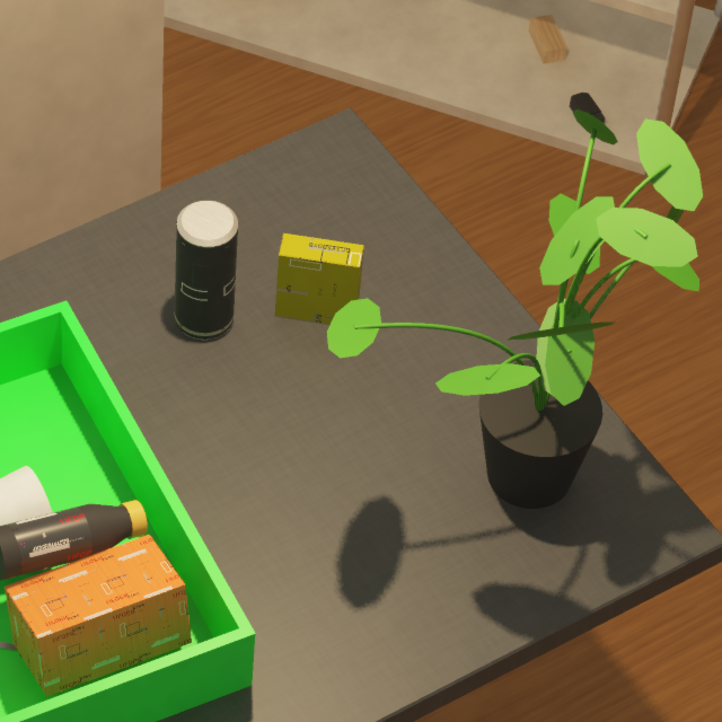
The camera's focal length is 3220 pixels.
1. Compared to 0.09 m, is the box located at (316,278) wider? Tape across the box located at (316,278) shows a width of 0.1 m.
yep
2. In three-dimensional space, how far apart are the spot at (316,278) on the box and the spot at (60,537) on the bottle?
Straight line: 0.52 m.
